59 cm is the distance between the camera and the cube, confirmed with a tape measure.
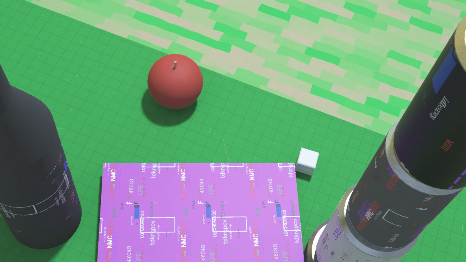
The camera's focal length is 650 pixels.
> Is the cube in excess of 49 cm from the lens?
yes
